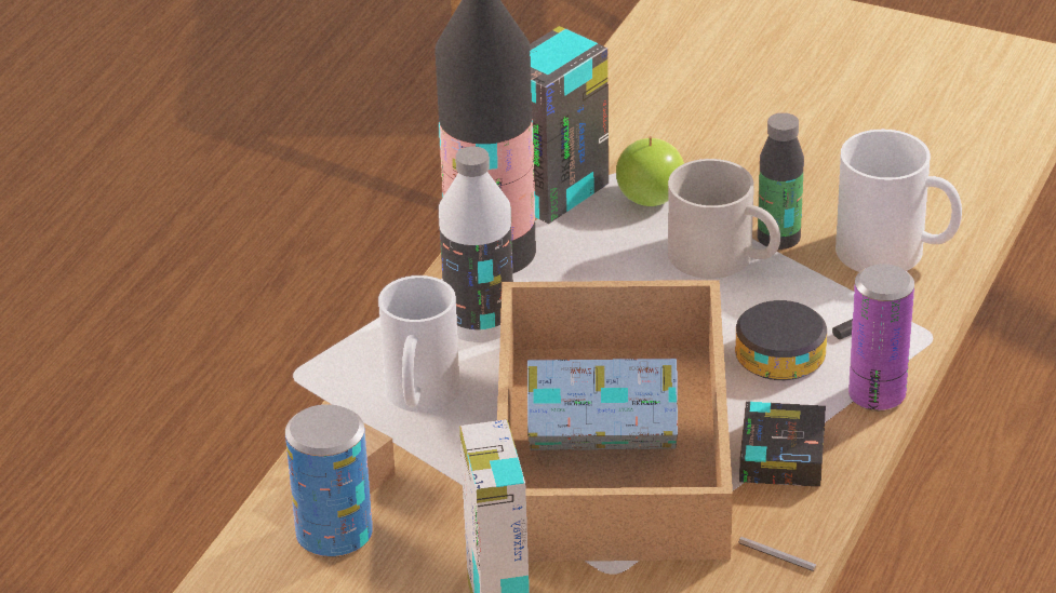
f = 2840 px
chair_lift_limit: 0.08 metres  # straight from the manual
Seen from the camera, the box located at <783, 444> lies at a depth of 2.51 metres.
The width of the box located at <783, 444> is 0.07 metres.
